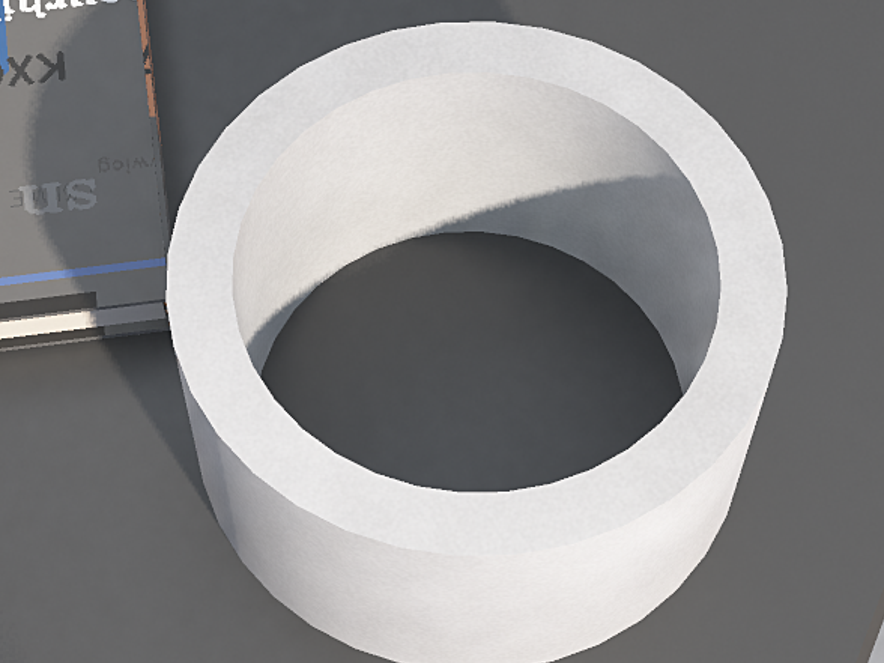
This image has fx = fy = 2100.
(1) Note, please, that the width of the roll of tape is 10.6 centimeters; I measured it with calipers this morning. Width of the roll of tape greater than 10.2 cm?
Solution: yes
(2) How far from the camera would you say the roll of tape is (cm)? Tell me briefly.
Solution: Relative to the camera, the roll of tape sits at a depth of 41.1 cm.
